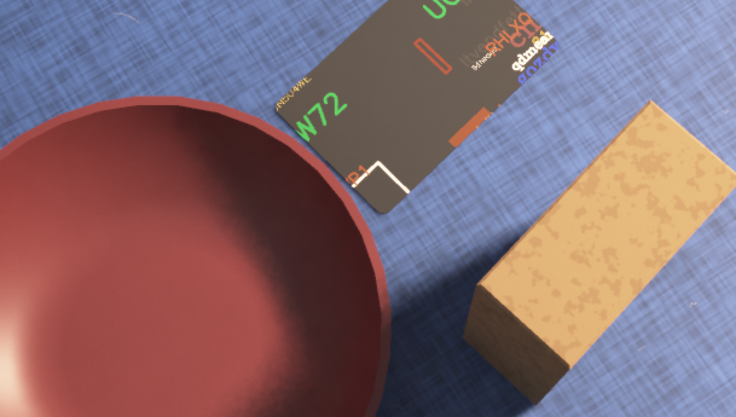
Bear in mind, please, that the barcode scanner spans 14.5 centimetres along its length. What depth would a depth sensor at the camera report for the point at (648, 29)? 46.5 centimetres.
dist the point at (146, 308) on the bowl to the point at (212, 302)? 2.1 centimetres.
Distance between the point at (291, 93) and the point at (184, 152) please 4.5 centimetres.
